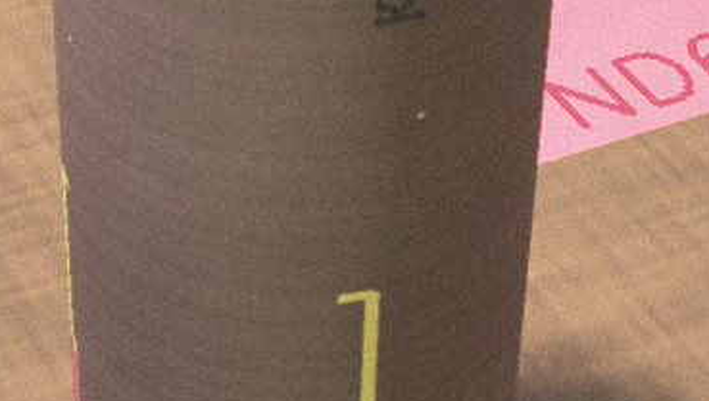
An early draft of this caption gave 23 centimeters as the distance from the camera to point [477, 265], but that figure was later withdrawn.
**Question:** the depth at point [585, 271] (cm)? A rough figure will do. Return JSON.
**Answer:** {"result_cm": 38}

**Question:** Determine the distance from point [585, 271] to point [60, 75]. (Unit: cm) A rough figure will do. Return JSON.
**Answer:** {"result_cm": 14}

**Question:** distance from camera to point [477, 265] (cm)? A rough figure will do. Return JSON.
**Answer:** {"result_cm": 27}

